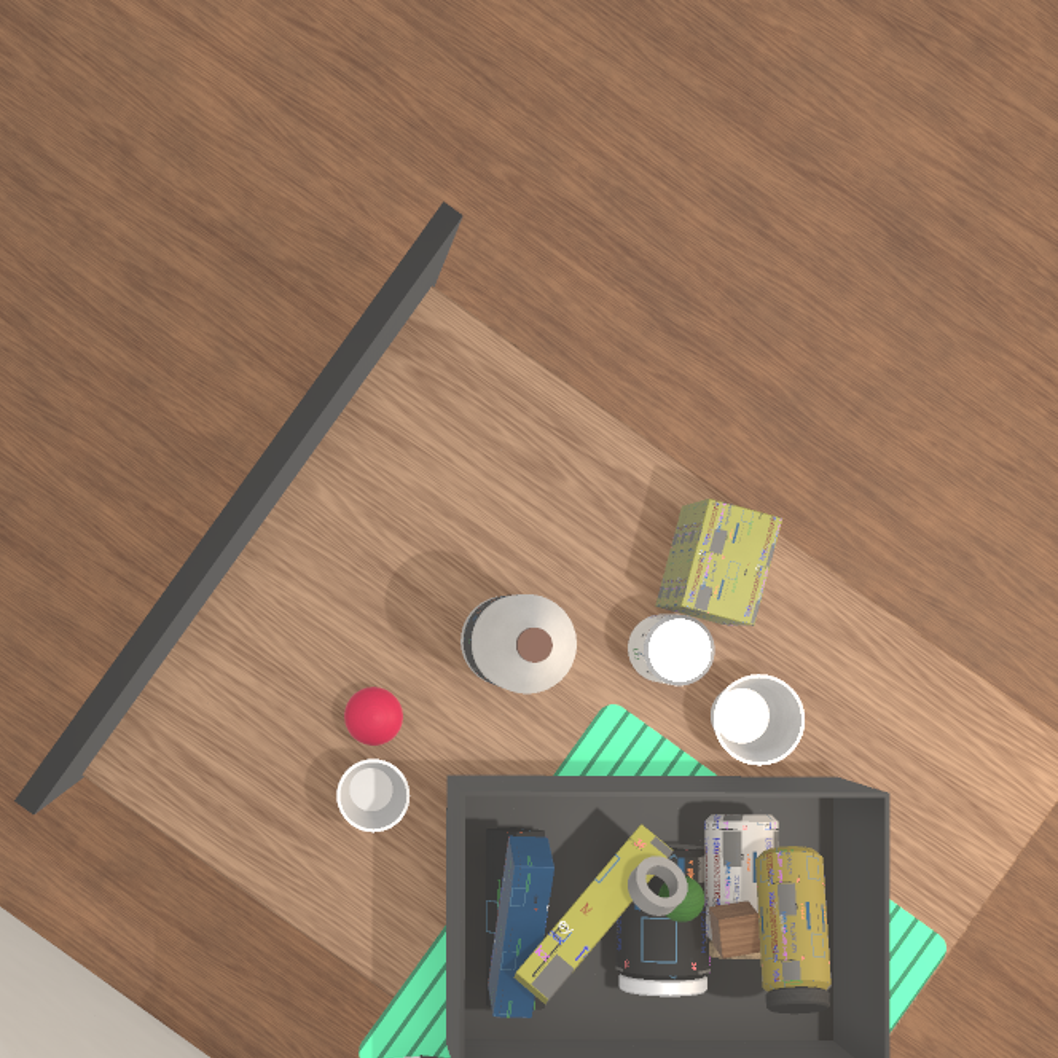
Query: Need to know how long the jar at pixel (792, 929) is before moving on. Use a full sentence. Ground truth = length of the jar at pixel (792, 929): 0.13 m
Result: Along its longest axis, the jar at pixel (792, 929) measures 0.13 m.
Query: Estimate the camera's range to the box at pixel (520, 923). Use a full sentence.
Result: The camera depth at the box at pixel (520, 923) is 2.04 m.
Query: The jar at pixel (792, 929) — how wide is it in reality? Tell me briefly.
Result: The jar at pixel (792, 929) has a width of 0.05 m.
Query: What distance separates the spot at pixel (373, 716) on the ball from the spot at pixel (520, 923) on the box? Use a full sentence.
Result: Between the spot at pixel (373, 716) on the ball and the spot at pixel (520, 923) on the box, the distance is 0.22 m.
